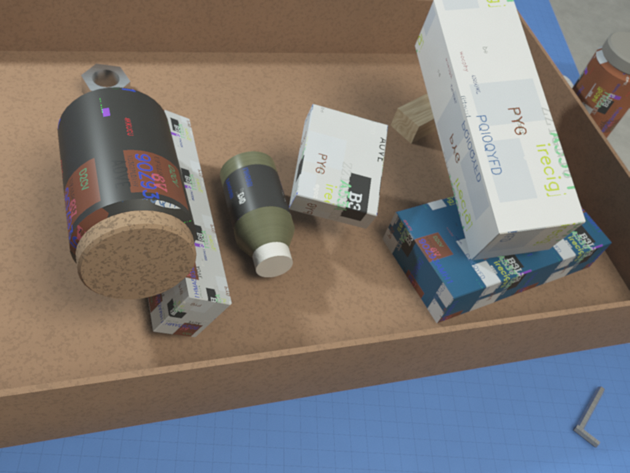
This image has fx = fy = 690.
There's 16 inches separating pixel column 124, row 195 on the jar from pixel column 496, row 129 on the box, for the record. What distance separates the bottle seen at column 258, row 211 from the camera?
29.7 inches
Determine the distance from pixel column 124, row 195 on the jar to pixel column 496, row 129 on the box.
16 inches
